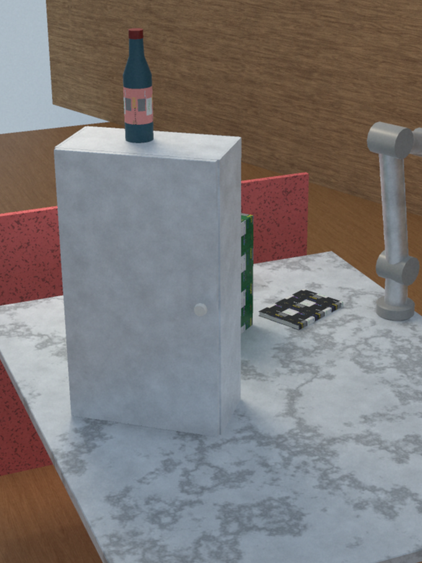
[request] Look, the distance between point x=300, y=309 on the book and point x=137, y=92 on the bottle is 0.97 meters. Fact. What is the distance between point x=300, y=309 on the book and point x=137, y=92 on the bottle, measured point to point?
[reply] 0.97 meters
